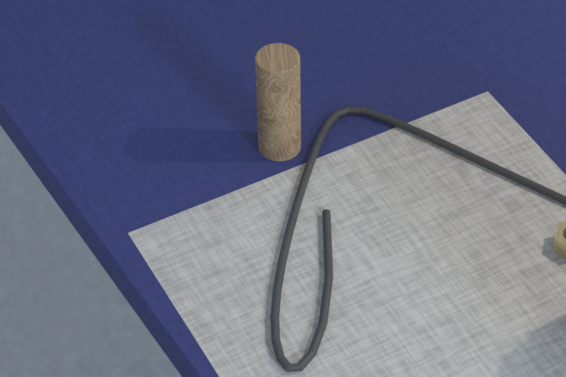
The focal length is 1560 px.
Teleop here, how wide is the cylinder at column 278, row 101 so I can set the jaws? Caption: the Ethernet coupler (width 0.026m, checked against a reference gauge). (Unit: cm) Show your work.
Distance from the camera ≈ 113.3 cm
Endpoints: (257, 102), (300, 102)
Size in pixels = 300 − 257 = 43 px
Real size = distance from the camera × size in pixels ÷ focal length = 113.3 × 43 ÷ 1560 = 3.1 cm
